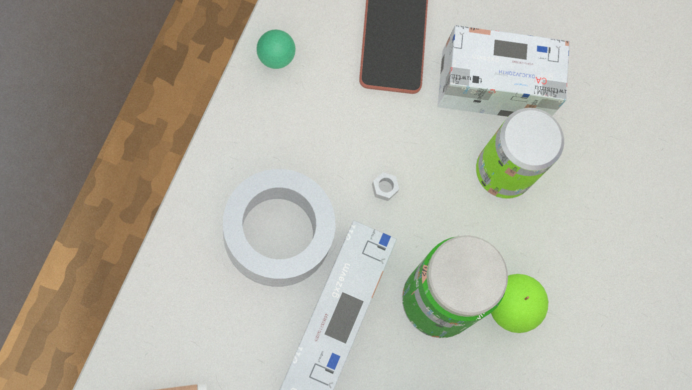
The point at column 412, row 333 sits 46.1 inches from the camera.
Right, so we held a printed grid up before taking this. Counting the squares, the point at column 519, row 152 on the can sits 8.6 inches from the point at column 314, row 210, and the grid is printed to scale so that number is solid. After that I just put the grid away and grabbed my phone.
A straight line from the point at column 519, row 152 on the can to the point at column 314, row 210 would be 8.6 inches long.
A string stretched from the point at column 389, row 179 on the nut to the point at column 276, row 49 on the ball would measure 7.4 inches.
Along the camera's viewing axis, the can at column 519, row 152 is 43.6 inches out.
